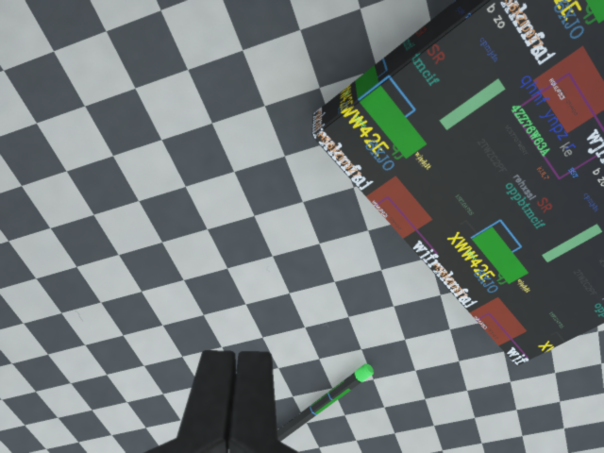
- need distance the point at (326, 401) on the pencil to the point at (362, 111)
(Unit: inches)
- 7.3 inches.
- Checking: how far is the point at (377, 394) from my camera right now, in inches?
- 13.1 inches.
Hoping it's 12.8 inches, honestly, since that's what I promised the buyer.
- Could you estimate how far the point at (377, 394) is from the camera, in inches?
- 13.1 inches.
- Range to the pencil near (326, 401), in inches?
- 12.9 inches.
